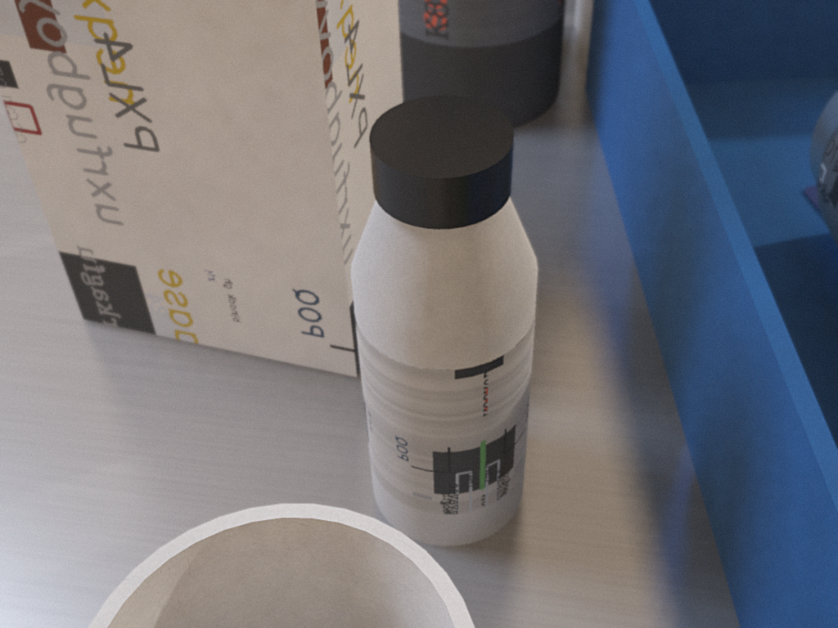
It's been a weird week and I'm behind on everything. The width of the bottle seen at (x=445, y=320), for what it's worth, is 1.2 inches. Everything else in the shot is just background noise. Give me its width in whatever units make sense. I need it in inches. Width-wise, the bottle seen at (x=445, y=320) comes in at 1.2 inches.
